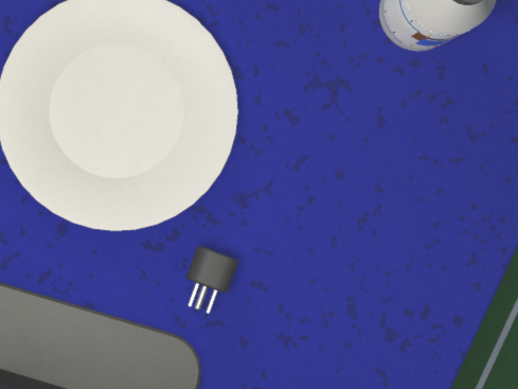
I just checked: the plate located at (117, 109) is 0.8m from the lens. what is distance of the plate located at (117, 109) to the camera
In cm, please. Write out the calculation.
Depth = 80.0 cm, as given
No estimate is needed, so the answer is 80.0 cm.
